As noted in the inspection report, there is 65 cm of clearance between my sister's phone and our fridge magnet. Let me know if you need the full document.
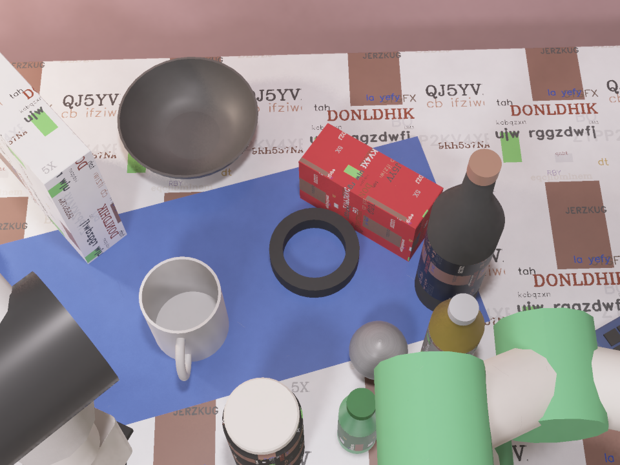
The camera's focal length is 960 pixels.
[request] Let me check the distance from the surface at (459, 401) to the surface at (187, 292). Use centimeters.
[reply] 52.5
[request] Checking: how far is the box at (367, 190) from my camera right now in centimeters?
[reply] 110.1
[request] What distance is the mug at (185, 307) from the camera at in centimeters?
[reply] 114
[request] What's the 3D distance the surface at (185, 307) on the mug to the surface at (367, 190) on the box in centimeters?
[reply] 25.7
